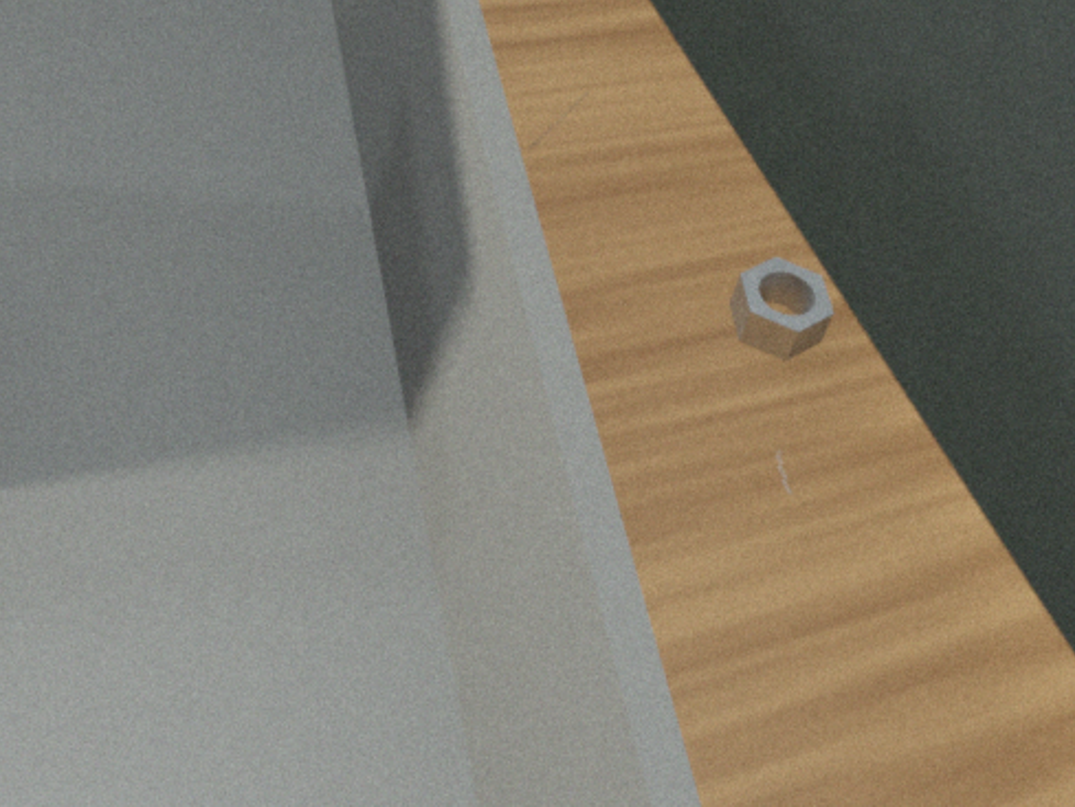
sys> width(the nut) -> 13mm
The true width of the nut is 13mm.
